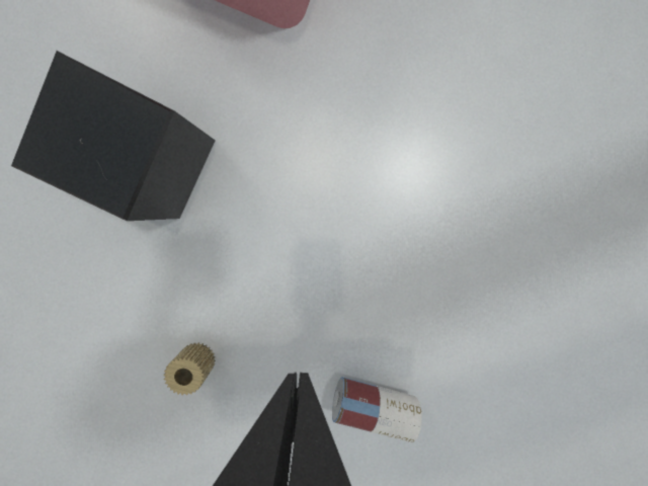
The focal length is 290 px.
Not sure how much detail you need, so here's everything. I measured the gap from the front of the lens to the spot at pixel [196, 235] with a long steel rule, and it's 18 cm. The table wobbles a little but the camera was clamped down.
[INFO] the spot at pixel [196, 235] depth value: 18 cm
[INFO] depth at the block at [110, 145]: 12.2 cm
